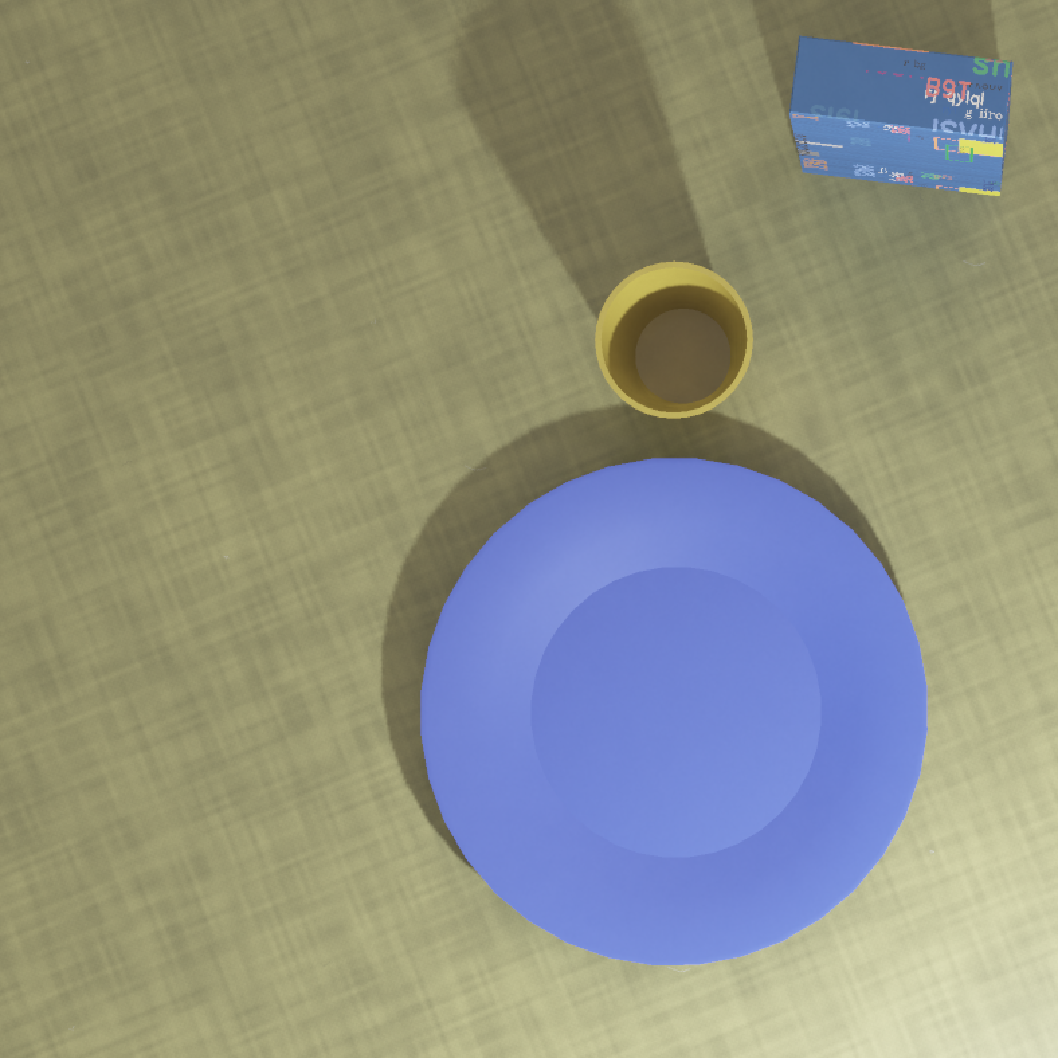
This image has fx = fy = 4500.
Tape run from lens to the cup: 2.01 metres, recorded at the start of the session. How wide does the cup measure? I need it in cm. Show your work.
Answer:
Depth ≈ 201.0 cm (given)
Endpoints: (618, 395), (728, 285)
Size in the image = √((728 − 618)² + (395 − 285)²) = 156 px
Actual size = depth × size in the image / focal length = 201.0 × 156 / 4500 = 7.0 cm
